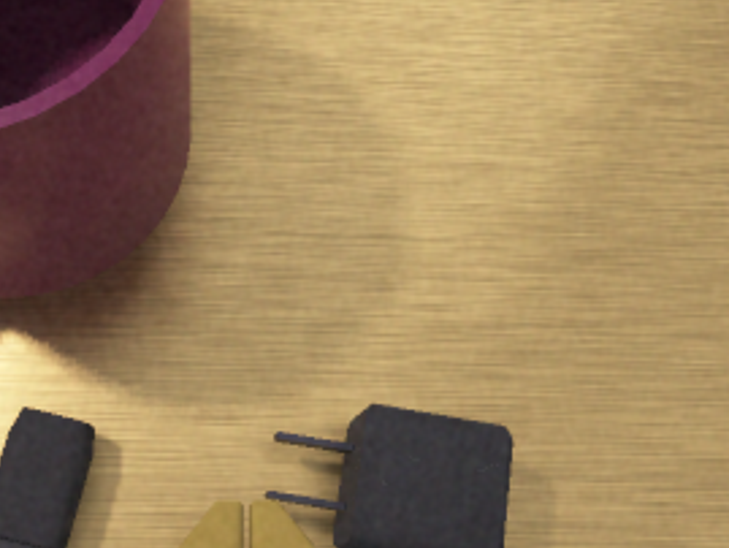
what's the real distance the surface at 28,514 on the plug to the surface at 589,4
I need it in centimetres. About 19.5 cm
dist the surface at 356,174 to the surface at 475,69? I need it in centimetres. About 4.5 cm
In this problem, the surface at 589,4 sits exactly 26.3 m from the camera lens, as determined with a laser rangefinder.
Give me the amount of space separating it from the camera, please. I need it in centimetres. 26.3 m can't be right. It looks like about 26.3 cm.
